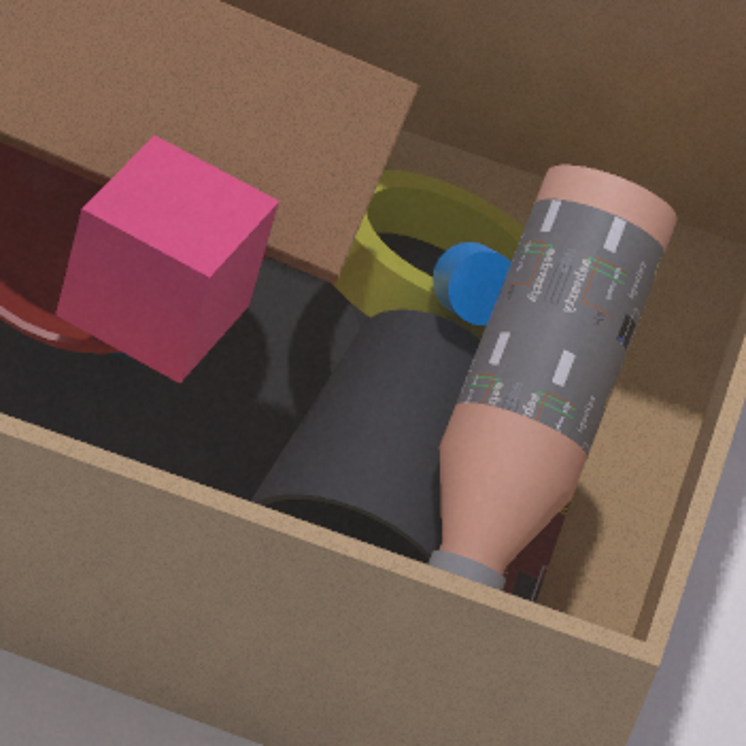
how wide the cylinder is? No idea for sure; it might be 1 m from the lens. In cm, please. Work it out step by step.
Depth ~ 142.1 cm
Opposite edges: (437, 268), (498, 292)
Span in the image = sqrt((498 - 437)**2 + (292 - 268)**2) = 66 px
Focal length ~ 3540 px
True span = depth * span in the image / focal length = 142.1 * 66 / 3540 = 2.6 cm
